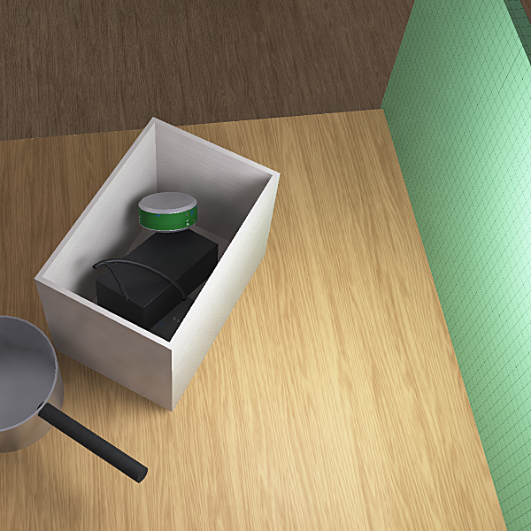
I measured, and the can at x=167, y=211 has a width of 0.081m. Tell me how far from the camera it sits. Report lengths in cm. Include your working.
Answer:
True size = 8.1 cm, as given
Edges: (139, 212), (196, 212)
Size in pixels = 196 - 139 = 57 px
Focal length ≈ 840 px
Depth = focal length × true size / size in pixels = 840 × 8.1 / 57 = 119.4 cm
